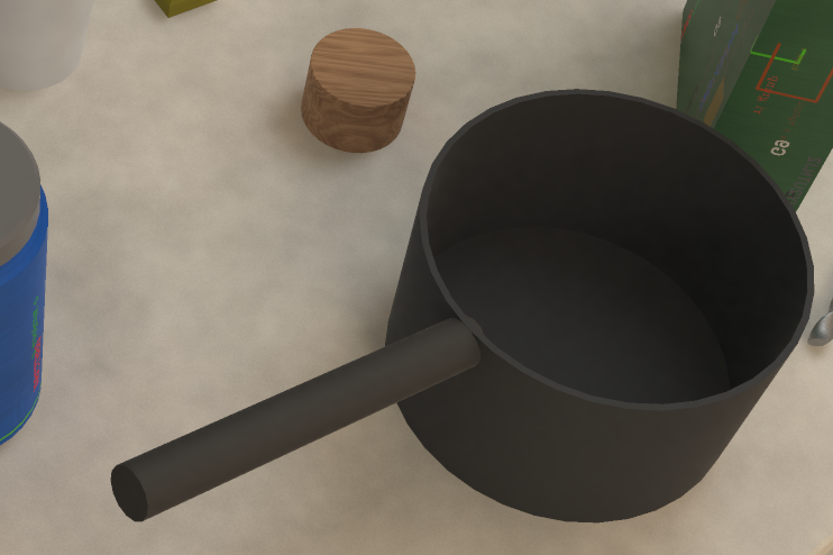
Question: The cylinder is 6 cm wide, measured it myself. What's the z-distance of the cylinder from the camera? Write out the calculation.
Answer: Real span ≈ 6.0 cm (from the question)
Endpoints: (307, 79), (408, 101)
Apparent span = √((408 - 307)² + (101 - 79)²) = 103 px
Focal length ≈ 1850 px
Depth = focal length · real span / apparent span = 1850 · 6.0 / 103 = 107.8 cm
